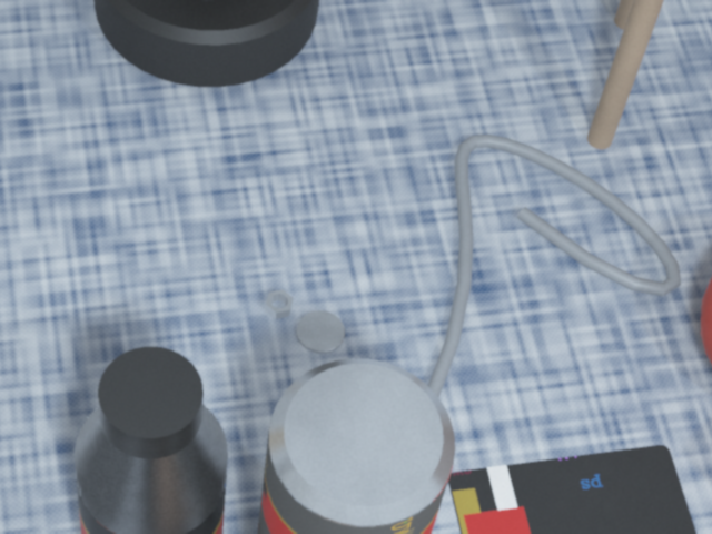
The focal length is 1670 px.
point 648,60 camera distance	73.5 cm
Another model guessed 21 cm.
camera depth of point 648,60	73.5 cm
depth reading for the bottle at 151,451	47.6 cm
